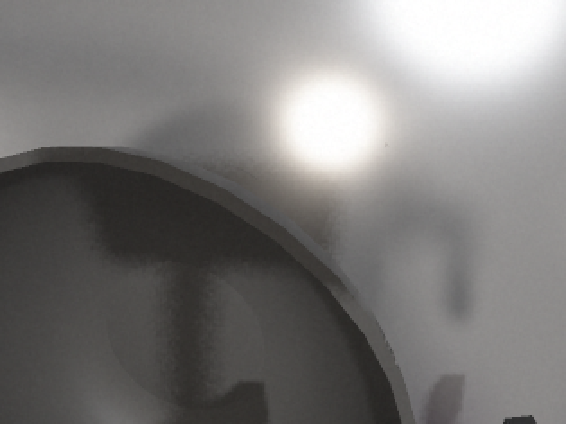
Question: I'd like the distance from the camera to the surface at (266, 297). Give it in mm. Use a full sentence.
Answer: The distance between the lens and the surface at (266, 297) is 150 millimeters.

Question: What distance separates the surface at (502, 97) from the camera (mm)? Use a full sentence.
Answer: The depth of the surface at (502, 97) is 128 millimeters.

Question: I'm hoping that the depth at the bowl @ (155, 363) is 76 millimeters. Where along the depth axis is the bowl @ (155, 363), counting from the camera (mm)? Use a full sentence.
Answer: Relative to the camera, the bowl @ (155, 363) sits at a depth of 166 millimeters.

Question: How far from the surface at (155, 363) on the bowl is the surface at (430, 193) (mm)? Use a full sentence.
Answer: The segment joining the surface at (155, 363) on the bowl and the surface at (430, 193) has a length of 113 millimeters.

